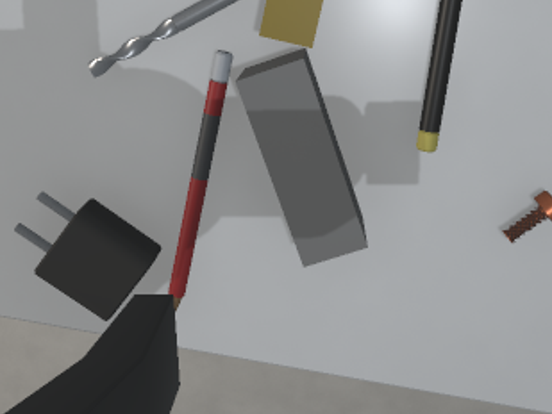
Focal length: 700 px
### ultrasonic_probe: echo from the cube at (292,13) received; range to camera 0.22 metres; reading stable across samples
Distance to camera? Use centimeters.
22

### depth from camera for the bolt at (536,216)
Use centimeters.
24.7

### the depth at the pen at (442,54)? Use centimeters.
23.1

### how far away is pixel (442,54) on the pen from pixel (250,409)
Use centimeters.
76.9

